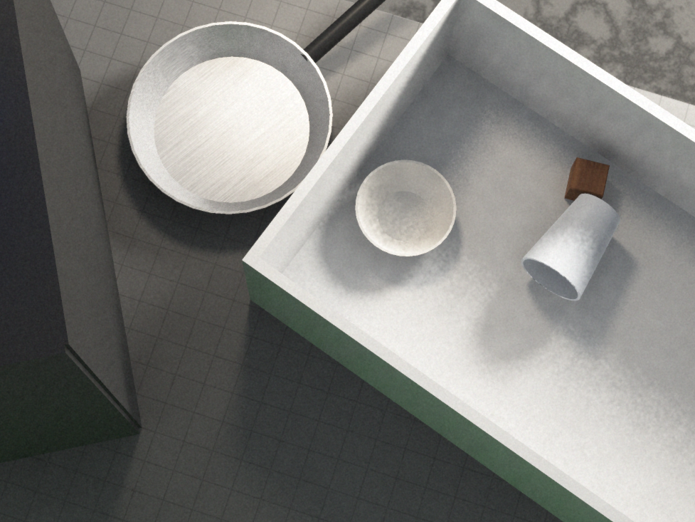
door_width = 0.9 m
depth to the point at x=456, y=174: 1.6 m.
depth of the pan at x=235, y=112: 1.6 m.
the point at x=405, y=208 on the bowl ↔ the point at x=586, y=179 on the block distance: 0.2 m.
